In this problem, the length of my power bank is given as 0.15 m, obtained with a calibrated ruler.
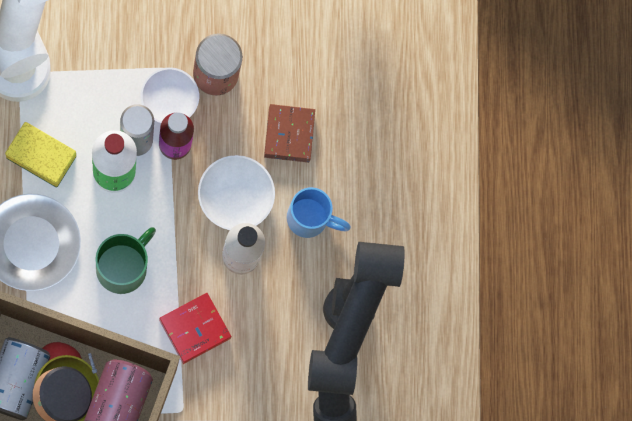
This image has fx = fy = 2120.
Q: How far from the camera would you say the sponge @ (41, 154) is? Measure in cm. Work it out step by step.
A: Real size ≈ 9.9 cm
Endpoints: (14, 138), (67, 170)
Size in pixels = √((67 - 14)² + (170 - 138)²) = 62 px
Distance from the camera = focal length · real size / size in pixels = 2120 · 9.9 / 62 = 338.5 cm
